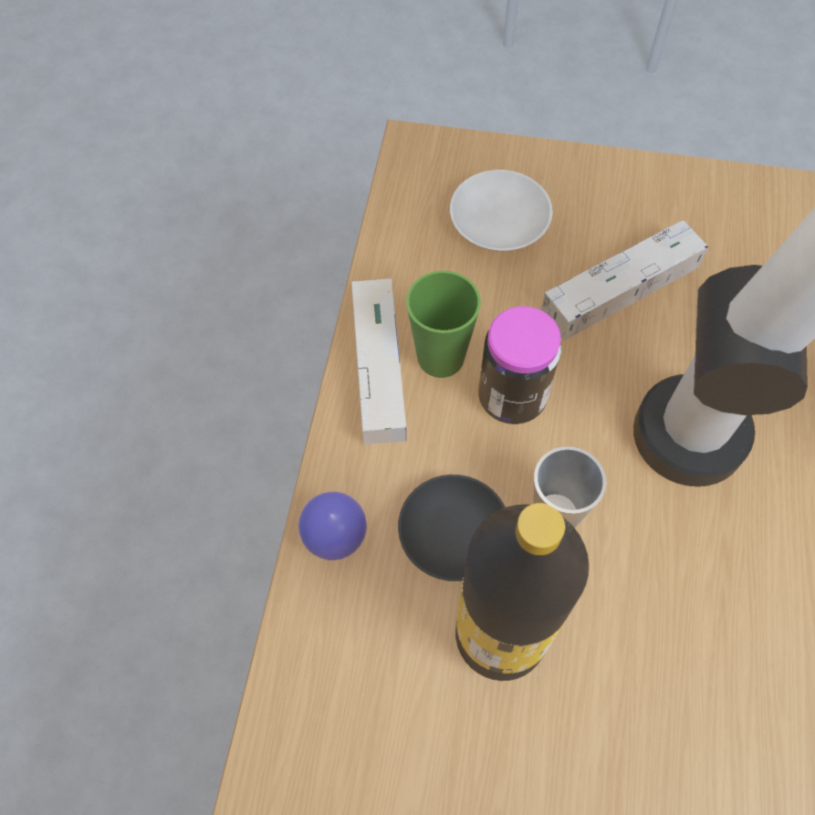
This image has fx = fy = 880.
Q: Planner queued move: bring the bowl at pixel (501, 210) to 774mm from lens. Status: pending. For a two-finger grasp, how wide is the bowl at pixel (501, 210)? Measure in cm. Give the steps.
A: Distance from the camera ~ 105.4 cm
Endpoints: (450, 210), (551, 210)
Size in the image = 551 - 450 = 101 px
Actual size = distance from the camera * size in the image / focal length = 105.4 * 101 / 880 = 12.1 cm
